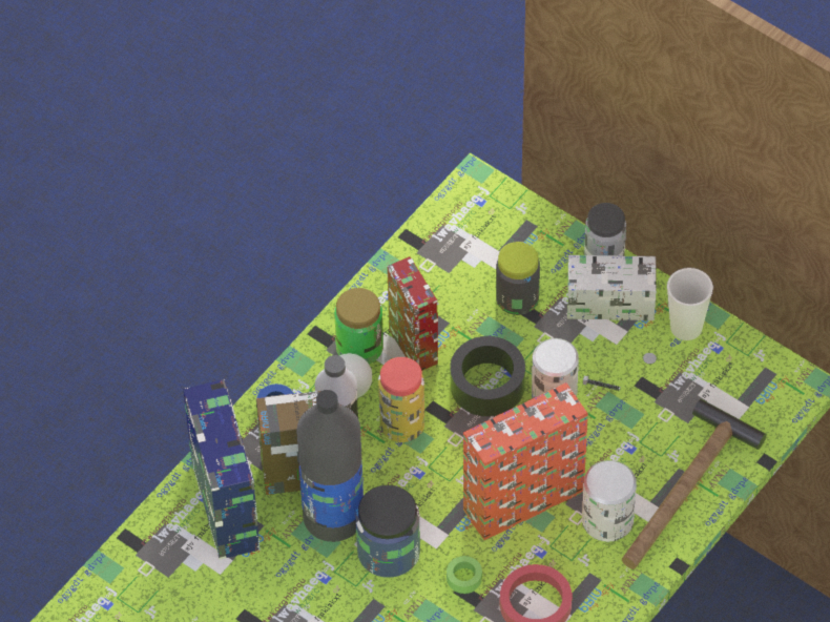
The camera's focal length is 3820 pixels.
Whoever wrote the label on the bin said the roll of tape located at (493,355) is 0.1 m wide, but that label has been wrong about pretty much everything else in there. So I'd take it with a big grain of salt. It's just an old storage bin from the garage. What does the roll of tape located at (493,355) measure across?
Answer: 0.11 m.
